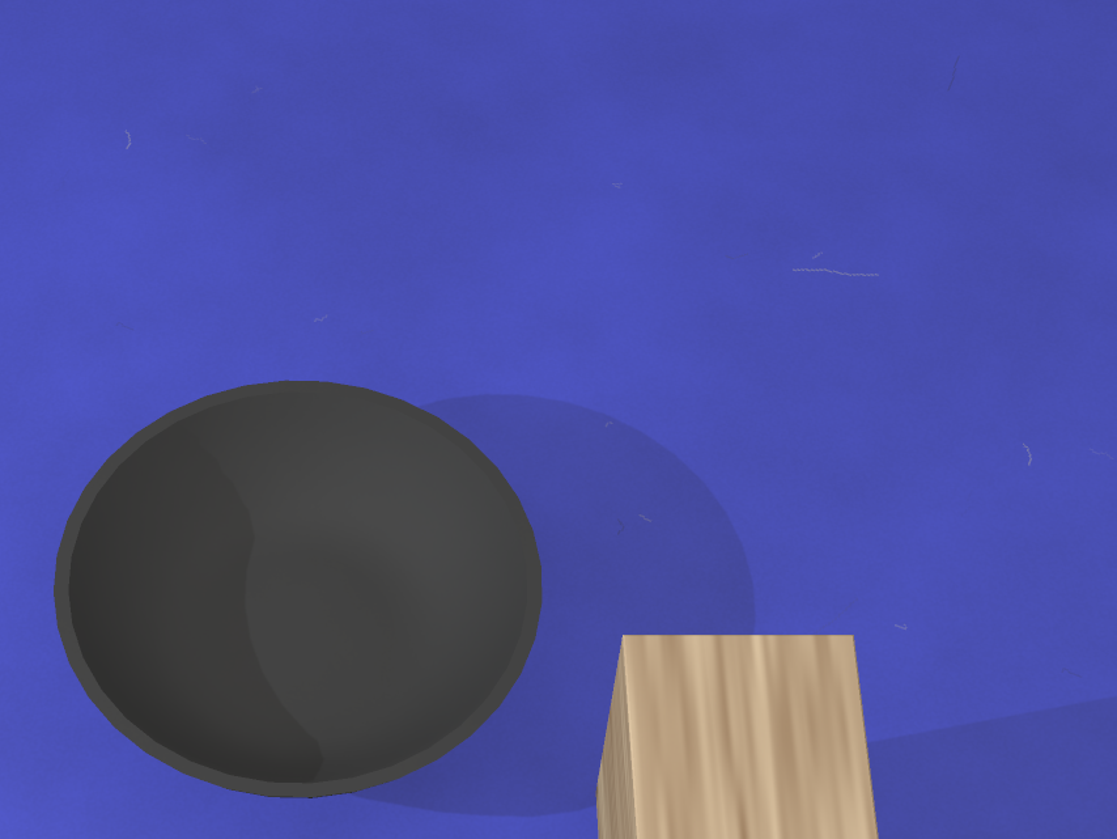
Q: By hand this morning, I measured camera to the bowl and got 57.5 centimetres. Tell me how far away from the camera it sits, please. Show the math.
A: Distance from the camera = 57.5 cm (given)
Answer: 57.5 cm
